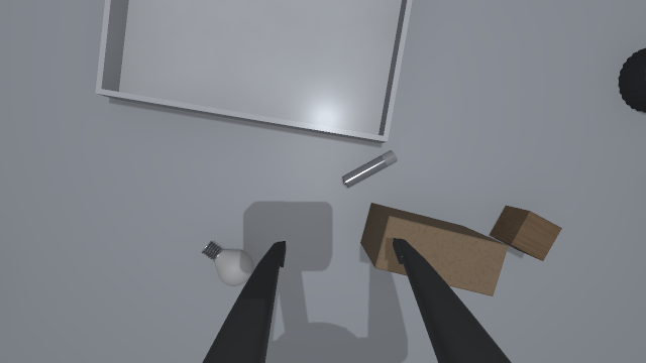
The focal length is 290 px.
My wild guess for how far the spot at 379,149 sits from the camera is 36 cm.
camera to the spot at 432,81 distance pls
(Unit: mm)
~230 millimeters.
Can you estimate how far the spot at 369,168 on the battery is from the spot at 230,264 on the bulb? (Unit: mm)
~126 millimeters.
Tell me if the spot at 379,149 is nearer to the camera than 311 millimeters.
Yes.
